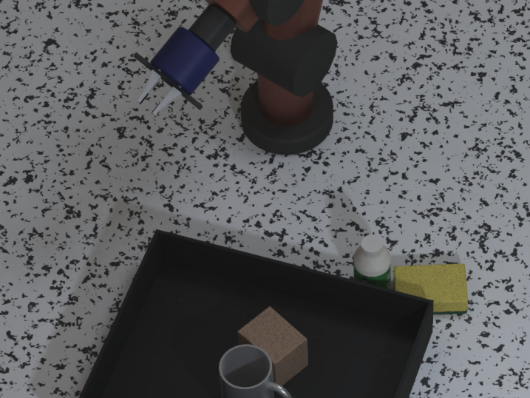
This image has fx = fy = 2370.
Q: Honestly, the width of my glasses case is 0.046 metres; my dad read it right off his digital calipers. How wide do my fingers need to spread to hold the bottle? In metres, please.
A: about 0.05 metres
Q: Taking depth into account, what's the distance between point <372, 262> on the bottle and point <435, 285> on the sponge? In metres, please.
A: about 0.1 metres
